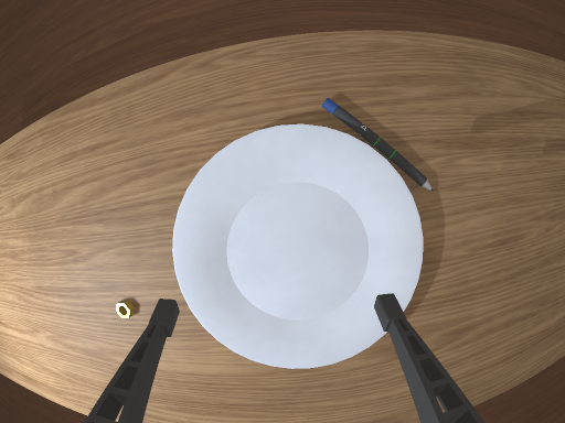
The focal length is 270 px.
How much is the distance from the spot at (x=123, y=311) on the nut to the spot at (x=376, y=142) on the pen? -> About 0.327 m, straight-line.
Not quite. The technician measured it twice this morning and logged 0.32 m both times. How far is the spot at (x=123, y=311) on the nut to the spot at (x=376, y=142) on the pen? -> That's given as 0.32 m.
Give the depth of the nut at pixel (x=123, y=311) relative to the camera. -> 0.256 m from the camera.
